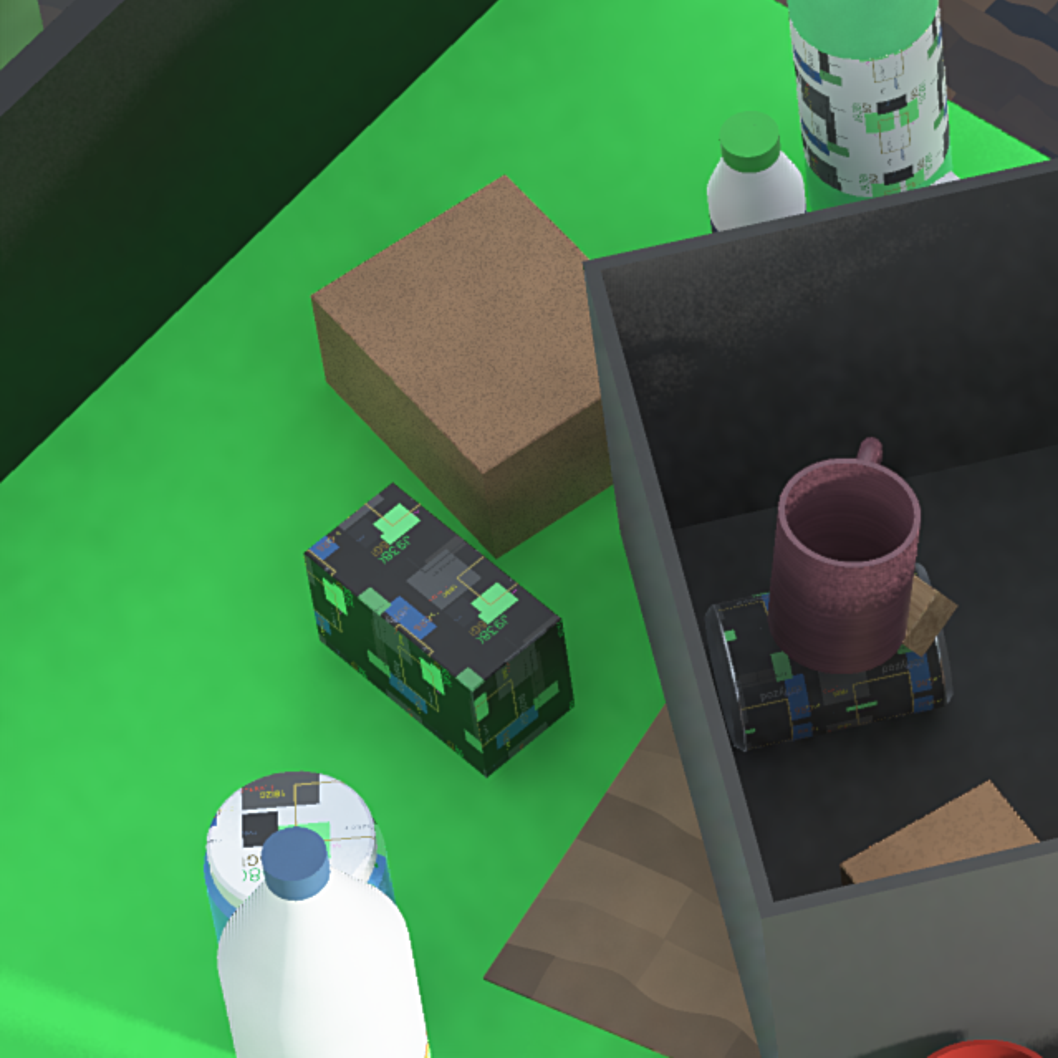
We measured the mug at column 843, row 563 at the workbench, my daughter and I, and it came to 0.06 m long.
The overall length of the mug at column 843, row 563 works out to 0.06 m.
